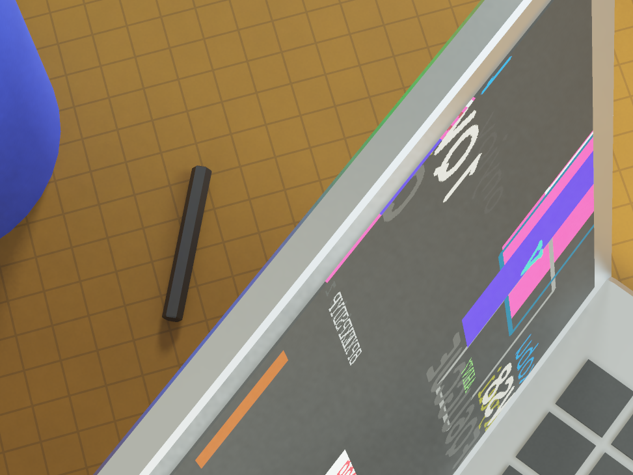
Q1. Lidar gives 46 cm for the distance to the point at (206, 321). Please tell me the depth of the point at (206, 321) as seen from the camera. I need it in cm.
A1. 46 centimetres

